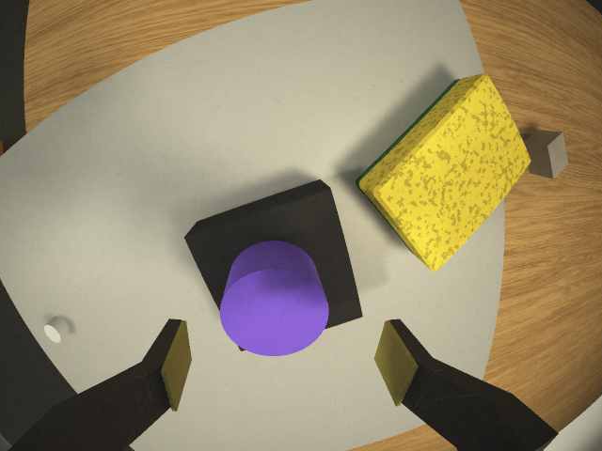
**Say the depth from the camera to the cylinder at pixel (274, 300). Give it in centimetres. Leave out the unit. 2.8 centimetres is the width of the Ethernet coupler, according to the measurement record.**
12

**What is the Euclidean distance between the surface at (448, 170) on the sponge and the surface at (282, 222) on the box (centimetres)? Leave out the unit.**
9.7

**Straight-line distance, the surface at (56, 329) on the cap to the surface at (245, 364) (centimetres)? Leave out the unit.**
17.3

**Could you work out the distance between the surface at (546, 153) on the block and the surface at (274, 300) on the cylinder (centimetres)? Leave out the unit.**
22.4

